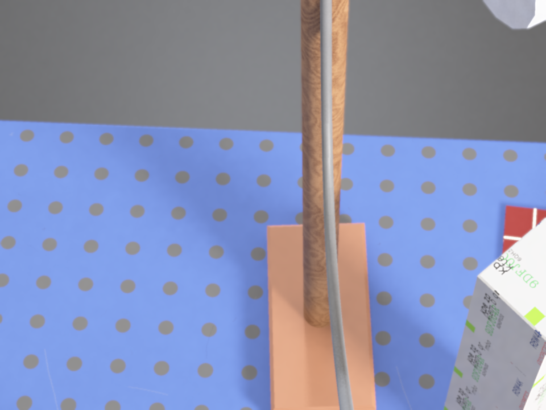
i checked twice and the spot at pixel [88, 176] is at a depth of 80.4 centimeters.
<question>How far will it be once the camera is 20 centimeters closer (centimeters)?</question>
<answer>60.4 centimeters.</answer>
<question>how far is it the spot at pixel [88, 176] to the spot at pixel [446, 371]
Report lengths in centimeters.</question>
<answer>24.2 centimeters.</answer>
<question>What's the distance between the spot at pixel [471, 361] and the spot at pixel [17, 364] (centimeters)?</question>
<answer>27.1 centimeters.</answer>
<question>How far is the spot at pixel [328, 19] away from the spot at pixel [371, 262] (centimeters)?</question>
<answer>30.7 centimeters.</answer>
